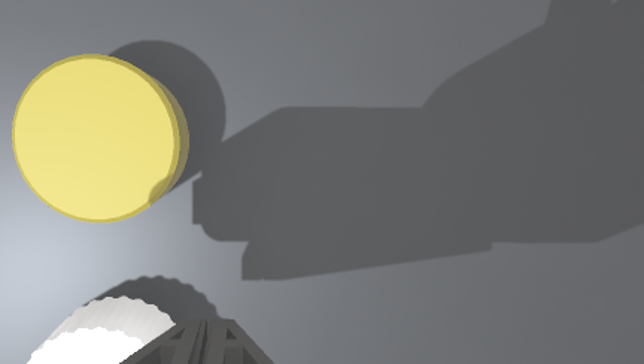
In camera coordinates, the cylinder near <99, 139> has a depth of 11.7 cm.
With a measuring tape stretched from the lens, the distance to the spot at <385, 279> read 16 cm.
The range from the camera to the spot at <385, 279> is 16 cm.
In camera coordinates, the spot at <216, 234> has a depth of 14.9 cm.
